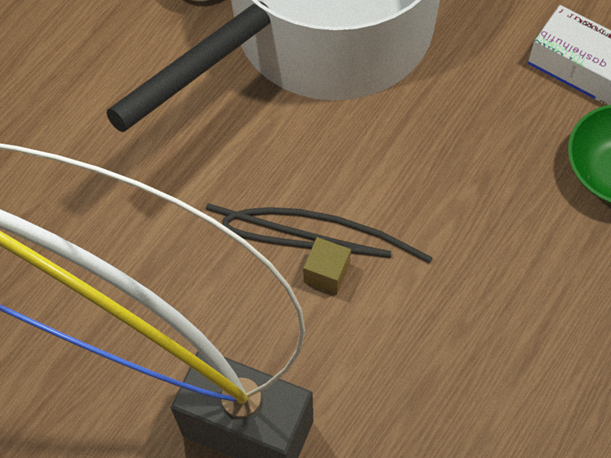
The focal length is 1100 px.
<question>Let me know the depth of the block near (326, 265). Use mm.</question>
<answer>921</answer>
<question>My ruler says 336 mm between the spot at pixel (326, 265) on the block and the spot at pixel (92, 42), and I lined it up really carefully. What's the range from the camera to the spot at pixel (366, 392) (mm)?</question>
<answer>907</answer>
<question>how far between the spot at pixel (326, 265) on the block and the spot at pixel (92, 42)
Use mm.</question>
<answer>336</answer>
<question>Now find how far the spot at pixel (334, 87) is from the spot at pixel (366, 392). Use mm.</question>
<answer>283</answer>
